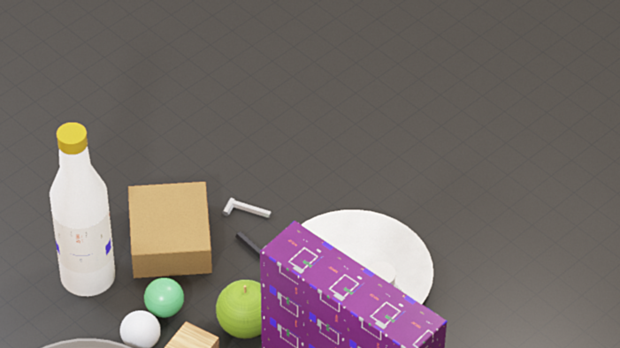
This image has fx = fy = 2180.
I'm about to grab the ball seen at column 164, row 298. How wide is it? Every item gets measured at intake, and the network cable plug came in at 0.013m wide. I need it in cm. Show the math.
Depth ≈ 236.0 cm
Opposite edges: (150, 284), (177, 311)
Size in pixels = √((177 − 150)² + (311 − 284)²) = 38 px
True size = depth × size in pixels ÷ focal length = 236.0 × 38 ÷ 2180 = 4.1 cm
